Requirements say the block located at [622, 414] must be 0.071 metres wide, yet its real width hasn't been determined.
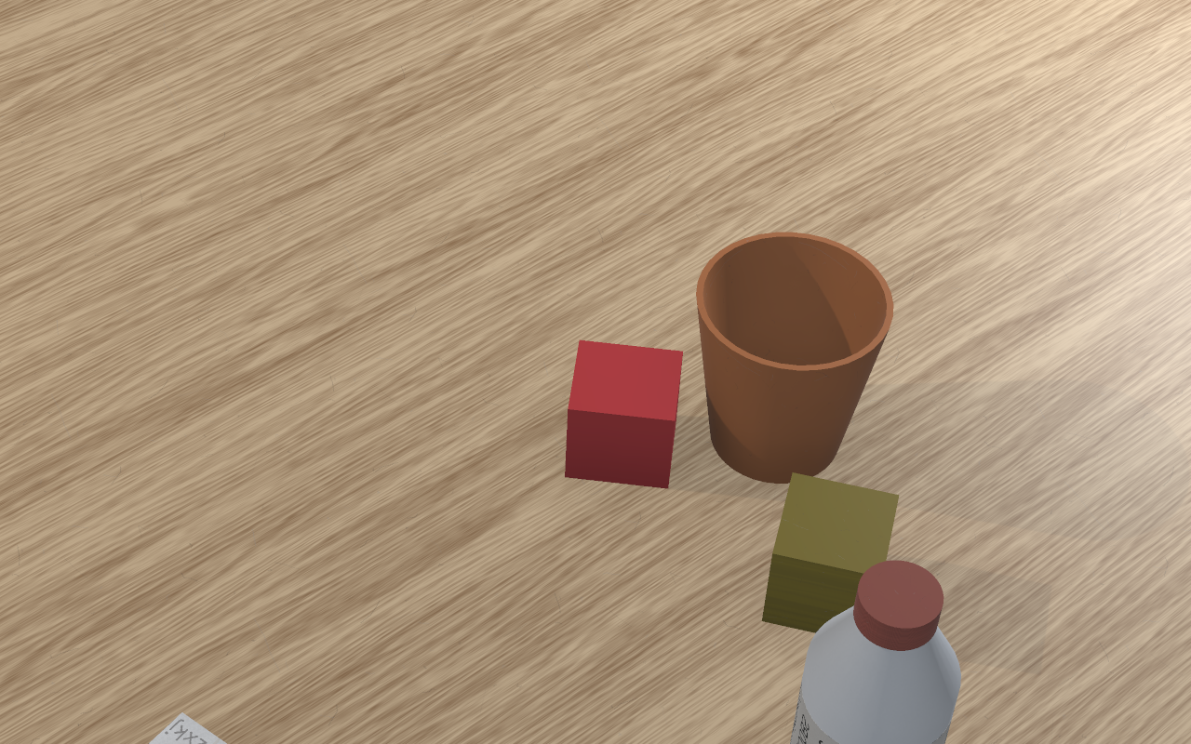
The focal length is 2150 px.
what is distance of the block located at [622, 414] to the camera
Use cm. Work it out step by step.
Actual span: about 4.8 cm
Opposite edges: (568, 408), (676, 420)
Apparent span = sqrt((676 - 568)^2 + (420 - 408)^2) = 109 px
Depth = focal length * actual span / apparent span = 2150 * 4.8 / 109 = 94.7 cm
